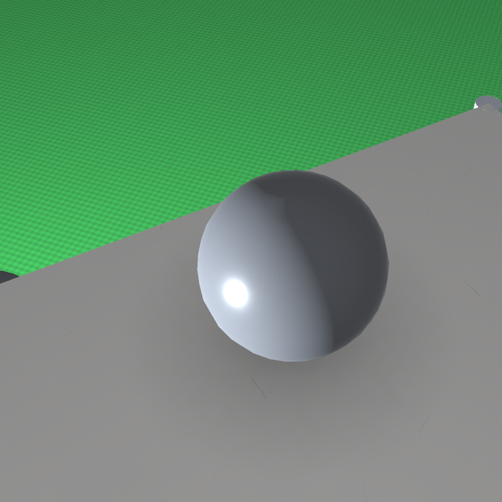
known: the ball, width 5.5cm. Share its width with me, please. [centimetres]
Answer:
5.5
